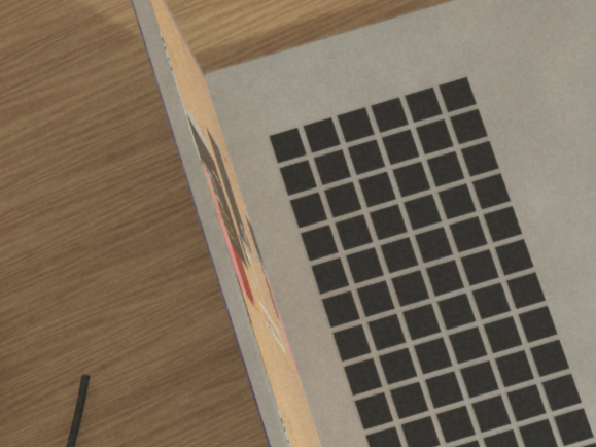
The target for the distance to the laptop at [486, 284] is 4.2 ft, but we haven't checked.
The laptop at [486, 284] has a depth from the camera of 4.7 ft.
